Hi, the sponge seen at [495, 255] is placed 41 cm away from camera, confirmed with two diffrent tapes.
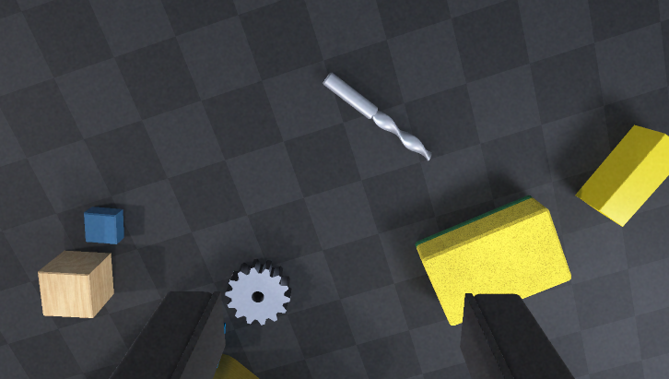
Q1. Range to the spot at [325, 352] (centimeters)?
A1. 49 cm

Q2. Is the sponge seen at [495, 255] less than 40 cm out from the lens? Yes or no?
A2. no

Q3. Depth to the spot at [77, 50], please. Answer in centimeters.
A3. 39 cm

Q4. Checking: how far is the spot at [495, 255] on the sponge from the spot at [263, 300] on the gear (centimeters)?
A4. 22 cm

